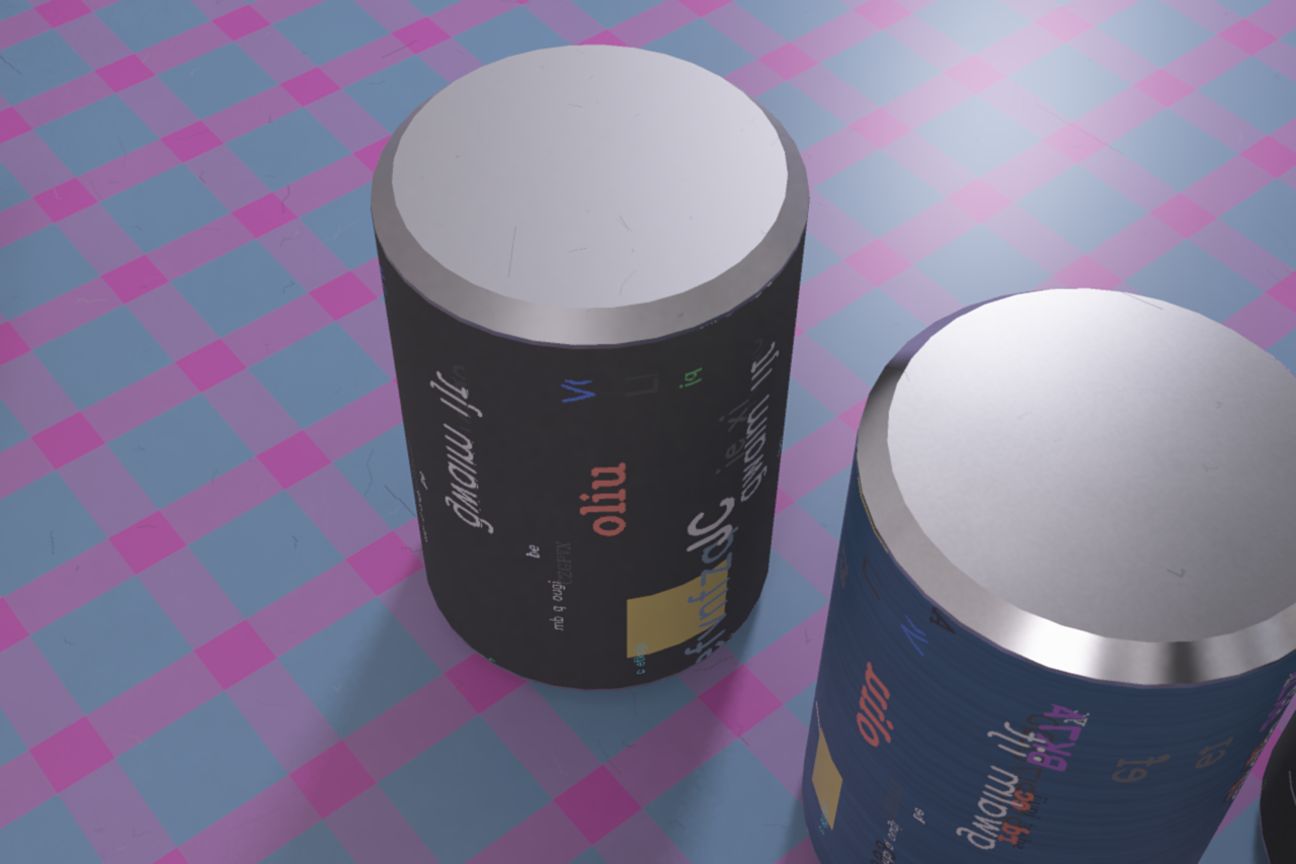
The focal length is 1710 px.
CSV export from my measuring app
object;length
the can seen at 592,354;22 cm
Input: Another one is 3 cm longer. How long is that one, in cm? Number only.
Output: 25
